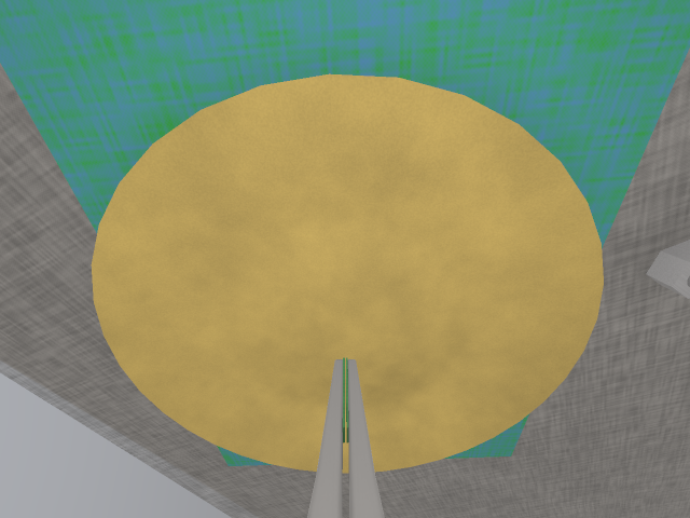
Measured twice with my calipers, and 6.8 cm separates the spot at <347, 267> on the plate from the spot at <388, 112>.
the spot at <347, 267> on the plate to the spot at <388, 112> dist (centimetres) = 6.8
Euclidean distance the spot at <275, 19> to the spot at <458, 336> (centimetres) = 16.5
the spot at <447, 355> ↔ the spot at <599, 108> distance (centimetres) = 13.3
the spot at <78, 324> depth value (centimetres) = 14.8
